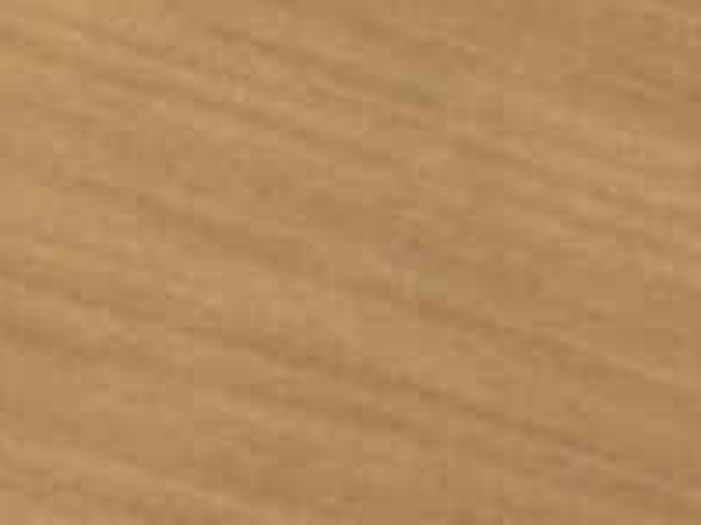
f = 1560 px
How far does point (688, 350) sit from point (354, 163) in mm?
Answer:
63 mm
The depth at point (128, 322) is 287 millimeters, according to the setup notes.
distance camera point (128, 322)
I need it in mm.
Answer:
287 mm
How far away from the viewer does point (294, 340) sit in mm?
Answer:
284 mm
